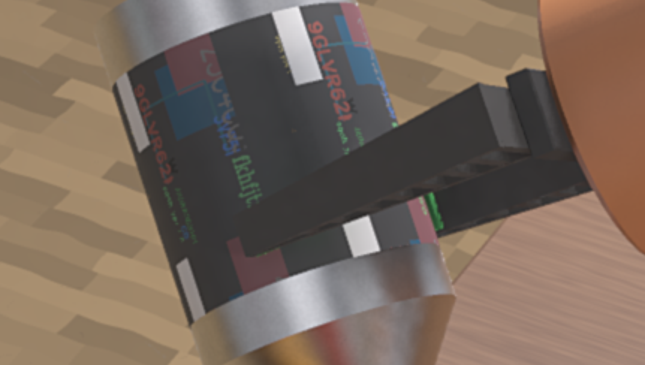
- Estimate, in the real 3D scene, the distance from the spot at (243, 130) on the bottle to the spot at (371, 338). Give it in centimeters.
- about 5.6 cm
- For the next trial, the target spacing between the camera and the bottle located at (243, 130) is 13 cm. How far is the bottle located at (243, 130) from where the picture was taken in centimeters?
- about 90.6 cm
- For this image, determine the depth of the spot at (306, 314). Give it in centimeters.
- about 89.9 cm
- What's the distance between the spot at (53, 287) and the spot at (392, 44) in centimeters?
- about 31.3 cm
